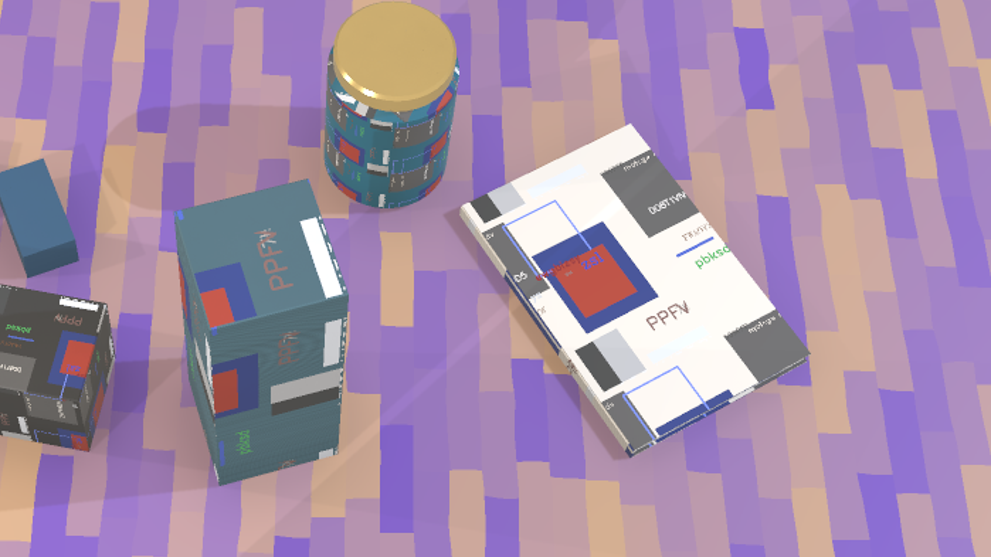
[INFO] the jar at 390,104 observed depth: 1083 mm.
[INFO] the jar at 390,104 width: 76 mm.
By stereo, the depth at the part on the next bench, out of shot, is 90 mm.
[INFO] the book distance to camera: 1139 mm.
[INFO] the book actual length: 189 mm.
